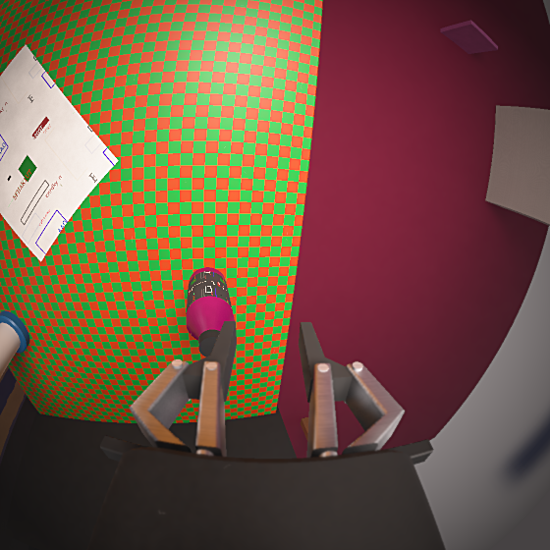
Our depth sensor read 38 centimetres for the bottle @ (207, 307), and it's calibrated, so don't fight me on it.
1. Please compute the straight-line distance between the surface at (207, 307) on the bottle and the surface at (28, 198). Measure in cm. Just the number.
45.2
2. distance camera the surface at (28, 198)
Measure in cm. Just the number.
32.8
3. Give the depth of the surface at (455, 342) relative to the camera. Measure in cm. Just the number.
278.4
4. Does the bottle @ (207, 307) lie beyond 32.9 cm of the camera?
yes
